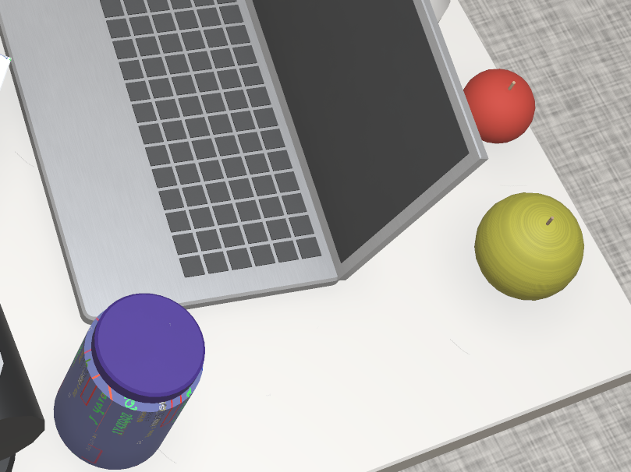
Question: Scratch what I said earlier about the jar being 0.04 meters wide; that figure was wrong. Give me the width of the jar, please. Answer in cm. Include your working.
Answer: Depth ≈ 166.2 cm
Edge pixels: (77, 351), (181, 410)
Size in the image = √((181 − 77)² + (410 − 351)²) = 120 px
Focal length ≈ 2460 px
Real size = depth × size in the image ÷ focal length = 166.2 × 120 ÷ 2460 = 8.1 cm
